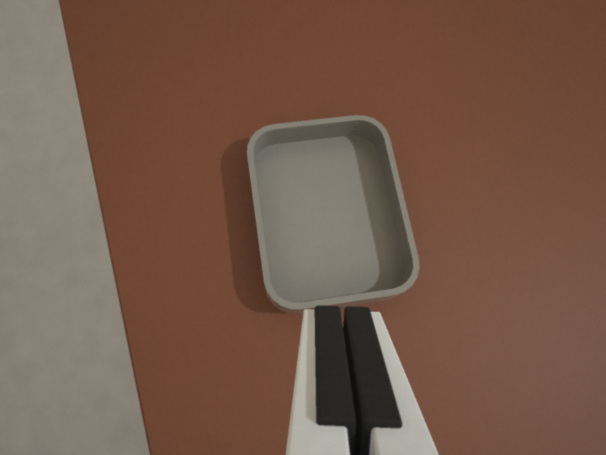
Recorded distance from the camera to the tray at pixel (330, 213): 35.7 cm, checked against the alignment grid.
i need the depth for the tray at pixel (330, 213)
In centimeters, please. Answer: 35.7 cm
